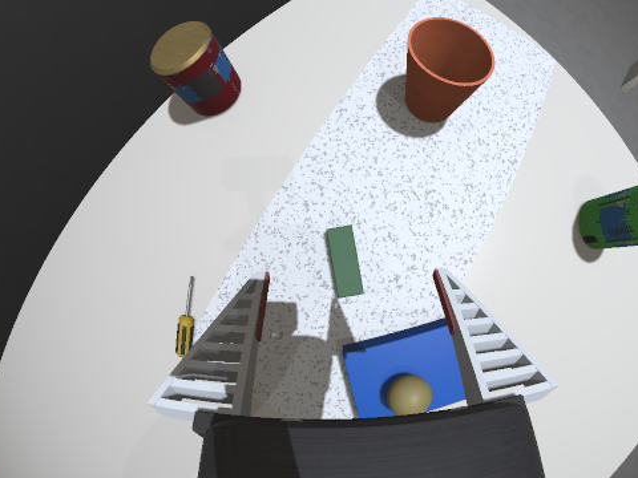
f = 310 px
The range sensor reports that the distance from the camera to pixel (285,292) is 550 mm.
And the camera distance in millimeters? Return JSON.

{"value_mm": 550}

